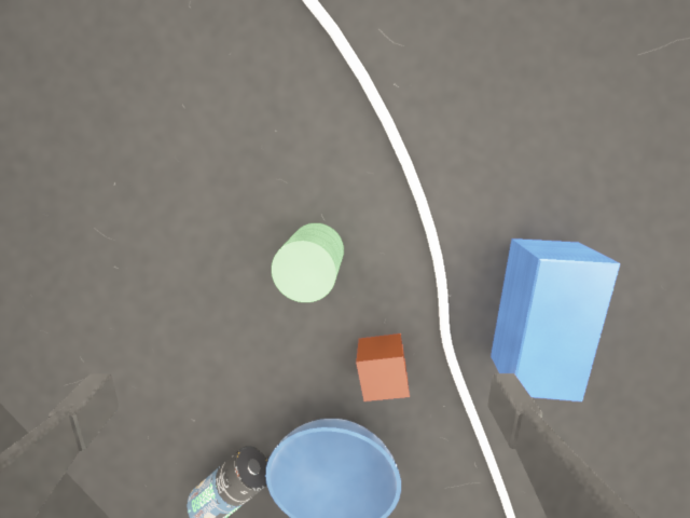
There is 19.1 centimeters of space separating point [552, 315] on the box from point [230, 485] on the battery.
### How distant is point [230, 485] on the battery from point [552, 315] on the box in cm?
19.1

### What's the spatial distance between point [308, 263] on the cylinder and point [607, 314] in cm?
15.1

